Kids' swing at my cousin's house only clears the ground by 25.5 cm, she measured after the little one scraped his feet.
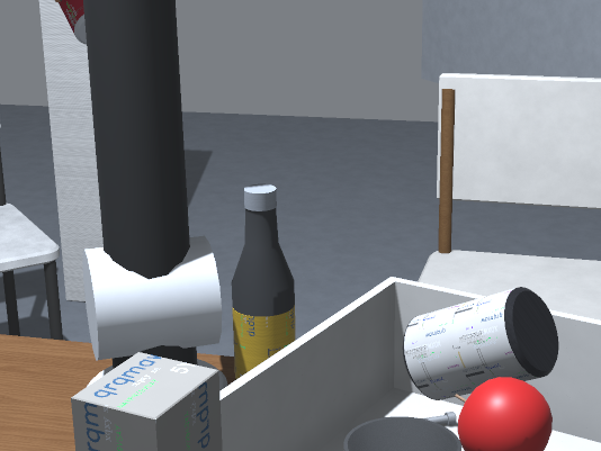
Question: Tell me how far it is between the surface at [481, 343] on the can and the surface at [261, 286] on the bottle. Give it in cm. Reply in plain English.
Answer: Straight line: 23.8 cm.

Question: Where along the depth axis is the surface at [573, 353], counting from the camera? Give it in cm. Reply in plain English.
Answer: The camera is 104.6 cm from the surface at [573, 353].

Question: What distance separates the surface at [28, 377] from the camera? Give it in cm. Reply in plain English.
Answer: It's about 121 cm away.

